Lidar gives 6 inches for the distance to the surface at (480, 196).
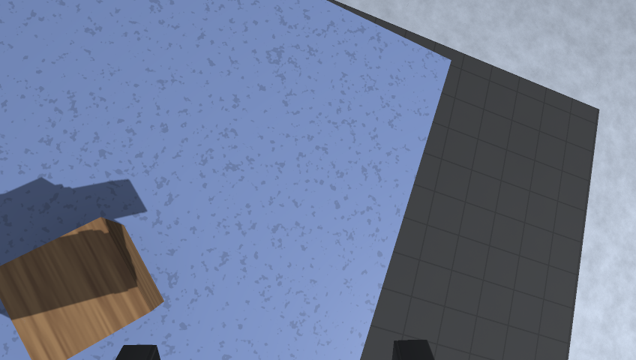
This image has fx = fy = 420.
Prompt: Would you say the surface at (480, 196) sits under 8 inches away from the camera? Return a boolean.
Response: True

